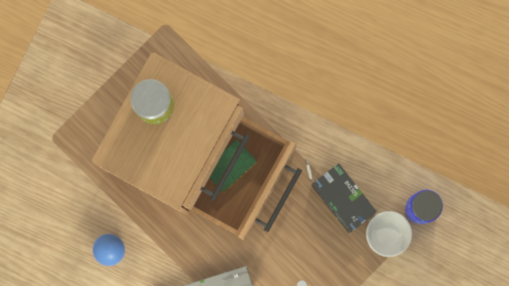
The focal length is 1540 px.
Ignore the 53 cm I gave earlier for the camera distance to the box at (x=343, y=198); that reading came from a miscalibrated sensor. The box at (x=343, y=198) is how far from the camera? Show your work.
True span ≈ 12.6 cm
Edge pixels: (324, 173), (362, 222)
Span in the image = sqrt((362 - 324)^2 + (222 - 173)^2) = 62 px
Distance from the camera = focal length * true span / span in the image = 1540 * 12.6 / 62 = 313.0 cm
